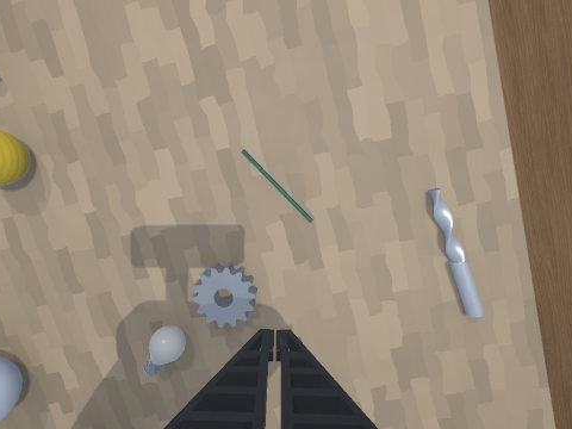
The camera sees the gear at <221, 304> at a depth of 21 centimetres.
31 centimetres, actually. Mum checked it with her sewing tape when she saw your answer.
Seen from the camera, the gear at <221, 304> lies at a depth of 31 centimetres.
